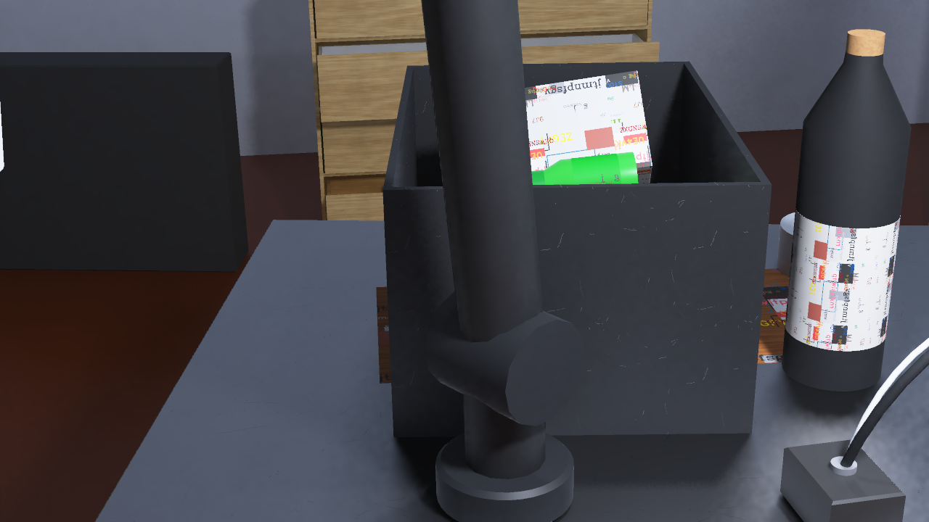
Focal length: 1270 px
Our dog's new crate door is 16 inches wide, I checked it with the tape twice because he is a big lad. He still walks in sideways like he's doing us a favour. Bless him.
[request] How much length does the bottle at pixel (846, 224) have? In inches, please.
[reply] Around 12.4 inches long.
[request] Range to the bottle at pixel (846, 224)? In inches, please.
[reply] Its depth is about 41.9 inches.
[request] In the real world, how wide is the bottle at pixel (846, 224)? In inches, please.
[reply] About 3.4 inches.
